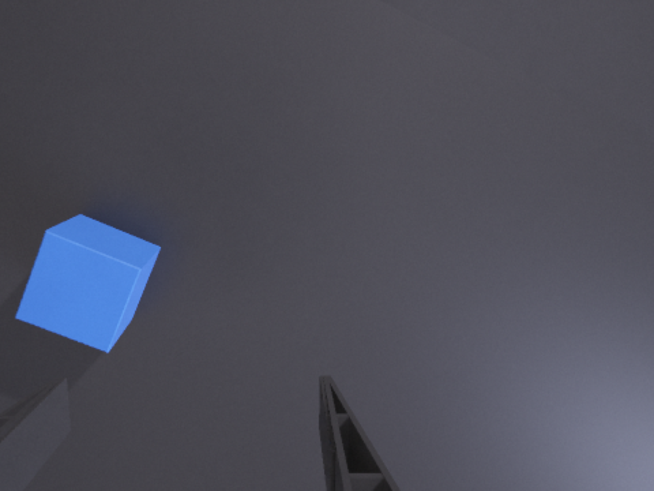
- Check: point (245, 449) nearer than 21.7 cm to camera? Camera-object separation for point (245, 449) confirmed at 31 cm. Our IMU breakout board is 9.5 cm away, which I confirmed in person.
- no
